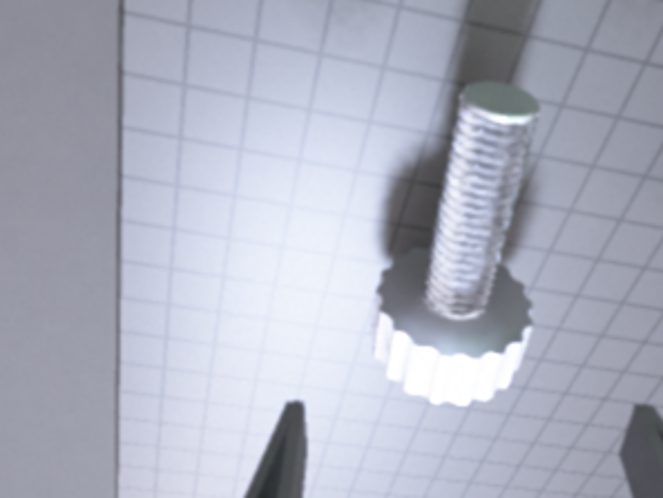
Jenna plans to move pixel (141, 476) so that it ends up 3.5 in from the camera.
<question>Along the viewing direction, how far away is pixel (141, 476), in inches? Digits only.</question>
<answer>9.7</answer>
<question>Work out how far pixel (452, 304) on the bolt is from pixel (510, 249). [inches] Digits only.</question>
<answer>1.3</answer>
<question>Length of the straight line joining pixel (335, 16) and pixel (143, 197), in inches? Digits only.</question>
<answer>2.7</answer>
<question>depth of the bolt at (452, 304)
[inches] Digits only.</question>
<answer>5.8</answer>
